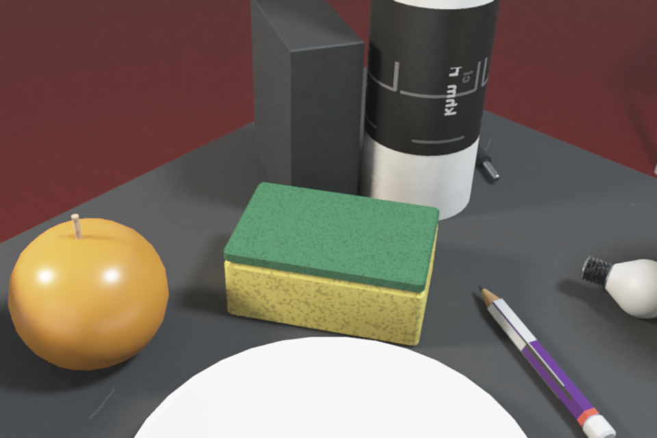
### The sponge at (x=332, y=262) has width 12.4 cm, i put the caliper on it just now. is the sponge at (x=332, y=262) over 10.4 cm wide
Yes

